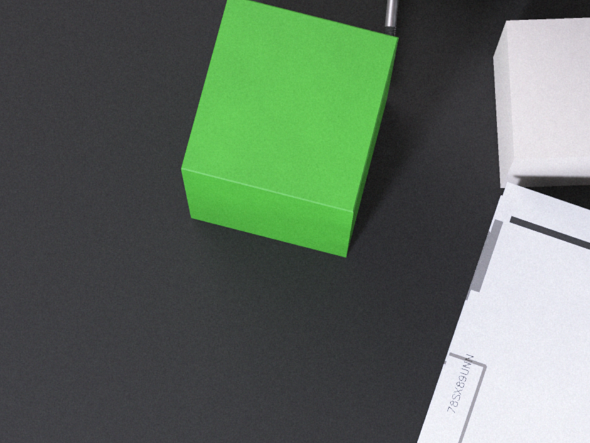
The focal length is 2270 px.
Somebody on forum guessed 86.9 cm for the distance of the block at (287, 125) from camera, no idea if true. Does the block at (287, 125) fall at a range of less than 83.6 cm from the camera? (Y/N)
Y
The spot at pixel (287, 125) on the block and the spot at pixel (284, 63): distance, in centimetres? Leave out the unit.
2
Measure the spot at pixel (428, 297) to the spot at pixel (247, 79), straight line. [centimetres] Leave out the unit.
11.6
